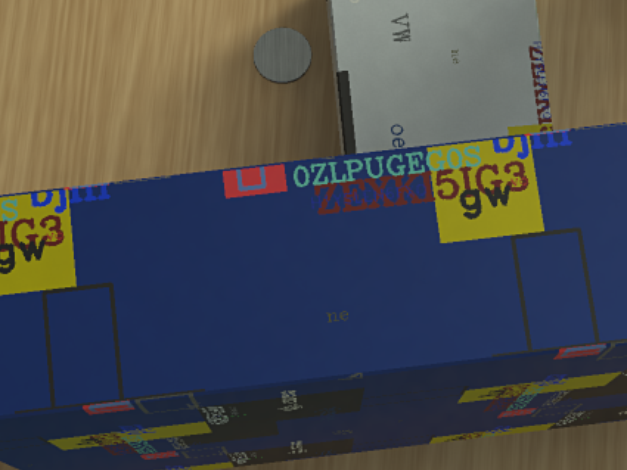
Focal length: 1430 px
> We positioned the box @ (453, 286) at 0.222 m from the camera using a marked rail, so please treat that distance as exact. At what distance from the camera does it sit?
0.222 m from the camera.
